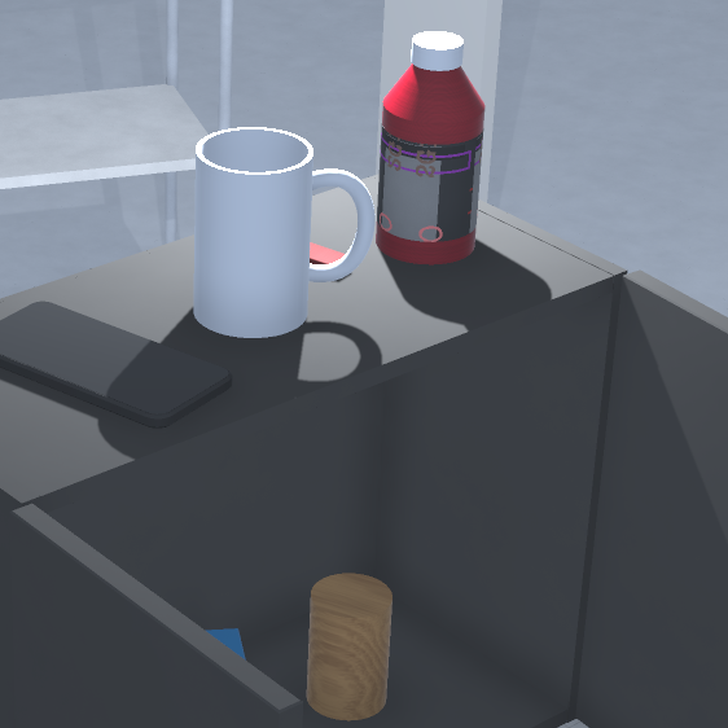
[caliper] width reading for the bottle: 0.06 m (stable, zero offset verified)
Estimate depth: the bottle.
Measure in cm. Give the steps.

Physical size ≈ 6.0 cm (as stated)
Endpoints: (381, 144), (481, 150)
Size in the image = √((481 - 381)² + (150 - 144)²) = 100 px
Focal length ≈ 2570 px
Distance = focal length × physical size / size in the image = 2570 × 6.0 / 100 = 154.2 cm
